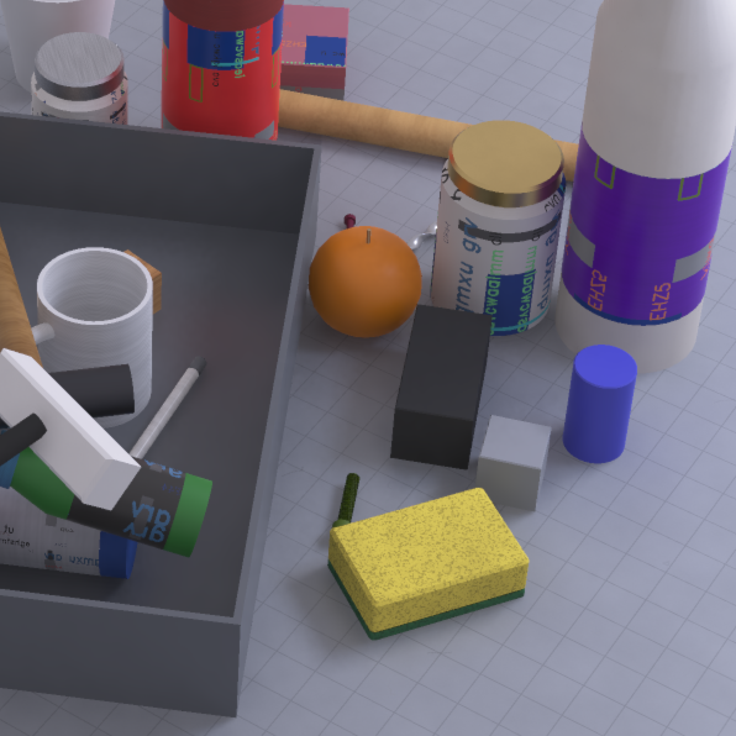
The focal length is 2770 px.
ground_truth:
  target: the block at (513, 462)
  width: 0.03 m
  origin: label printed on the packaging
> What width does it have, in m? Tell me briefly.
According to the information above, 0.03 m.
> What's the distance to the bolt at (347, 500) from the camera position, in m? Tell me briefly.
1.27 m from the camera.
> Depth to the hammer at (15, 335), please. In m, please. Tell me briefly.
1.22 m from the camera.
